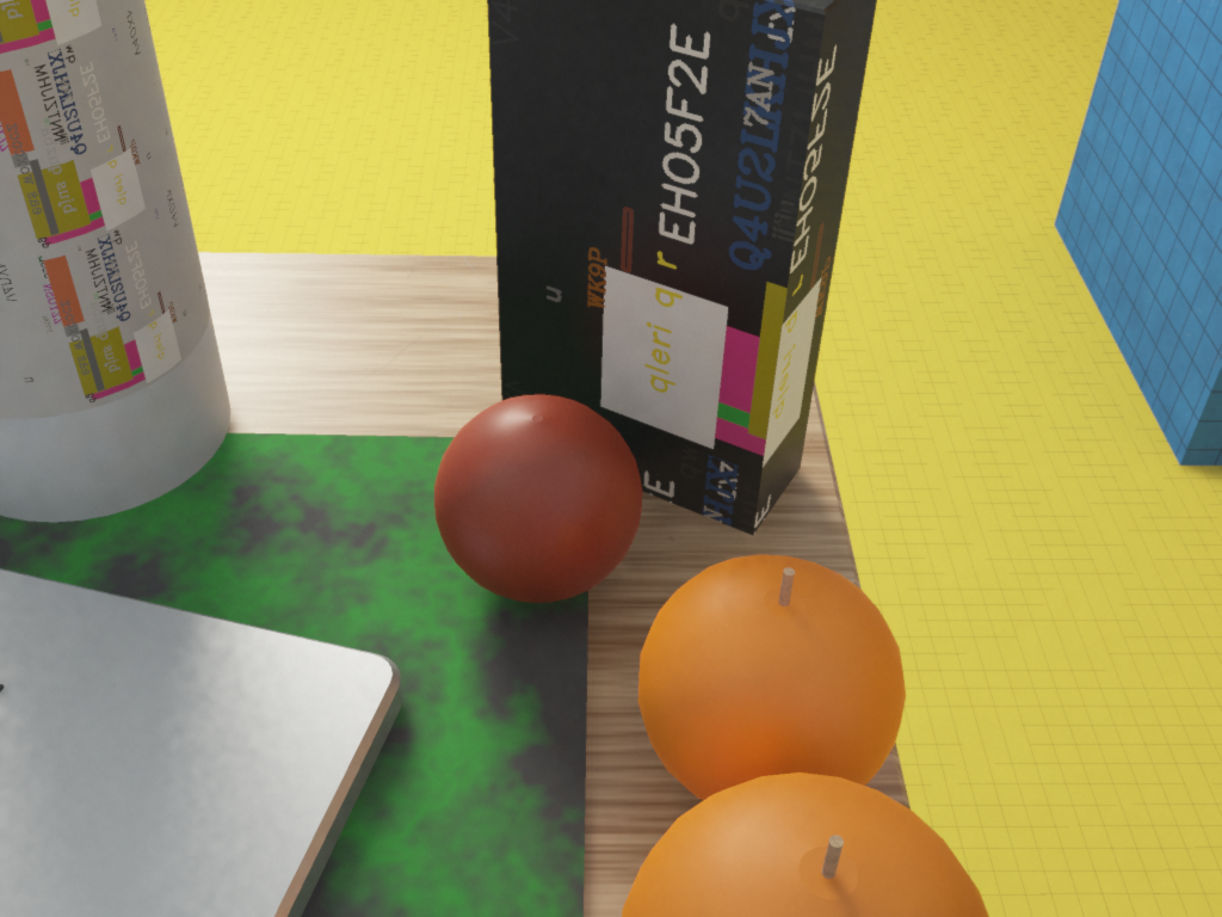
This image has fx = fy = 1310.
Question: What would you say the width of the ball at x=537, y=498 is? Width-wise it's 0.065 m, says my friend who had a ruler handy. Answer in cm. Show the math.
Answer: Actual size ≈ 6.5 cm (given)
Answer: 6.5 cm
